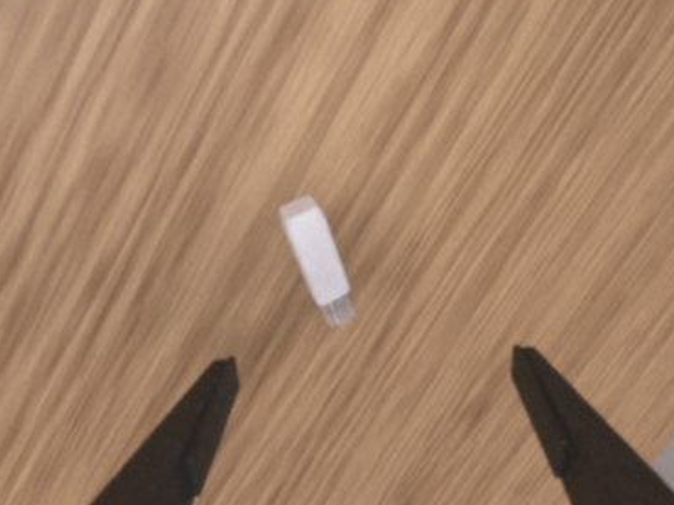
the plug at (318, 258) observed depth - 17.6cm
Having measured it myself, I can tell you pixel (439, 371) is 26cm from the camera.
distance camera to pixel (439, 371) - 26cm
